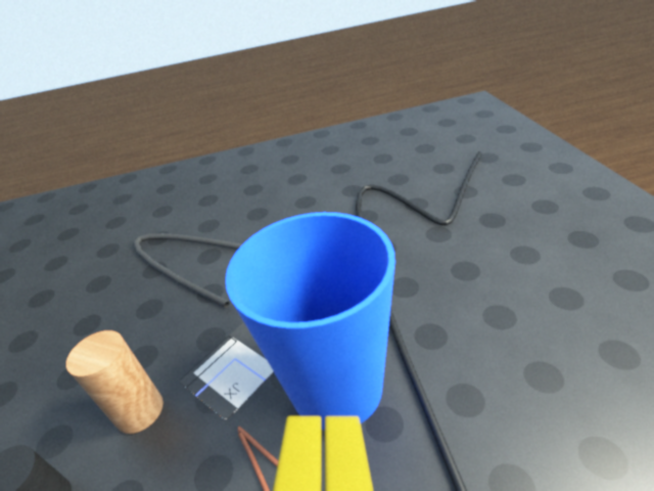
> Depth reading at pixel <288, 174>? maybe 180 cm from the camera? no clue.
Close to 53.5 cm.
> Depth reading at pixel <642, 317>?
30.6 cm from the camera.
